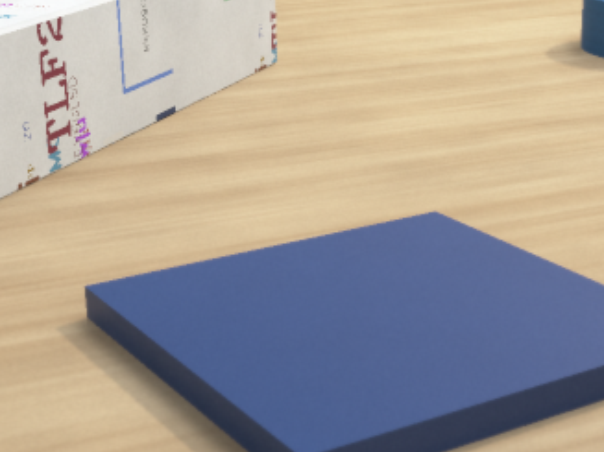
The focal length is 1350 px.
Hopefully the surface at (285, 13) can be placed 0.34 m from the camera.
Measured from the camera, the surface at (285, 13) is 0.54 m away.
